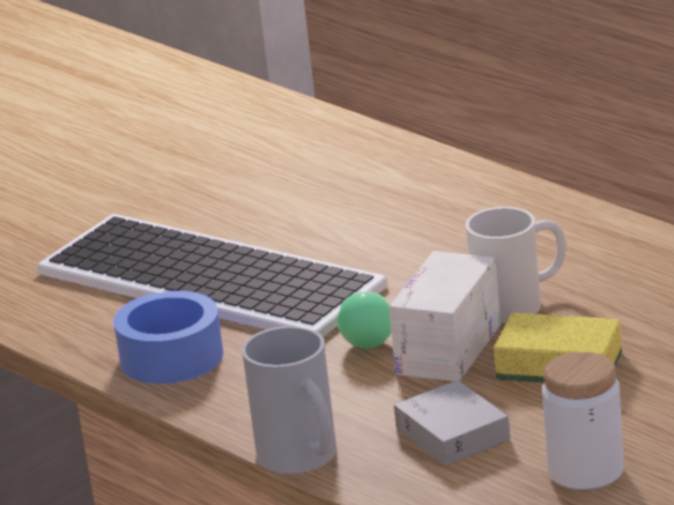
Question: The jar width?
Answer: I'd put it at 0.07m.

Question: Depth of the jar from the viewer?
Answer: That's 2.46m.

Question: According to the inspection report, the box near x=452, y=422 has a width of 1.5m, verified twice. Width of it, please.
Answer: Roughly 0.08m. The 1.5m figure must have the wrong number or unit.

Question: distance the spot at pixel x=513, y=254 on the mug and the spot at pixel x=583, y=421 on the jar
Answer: roughly 0.34m

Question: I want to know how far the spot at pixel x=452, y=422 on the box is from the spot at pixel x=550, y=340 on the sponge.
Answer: Somewhere around 0.16m.

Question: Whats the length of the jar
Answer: I make the jar about 0.13m.

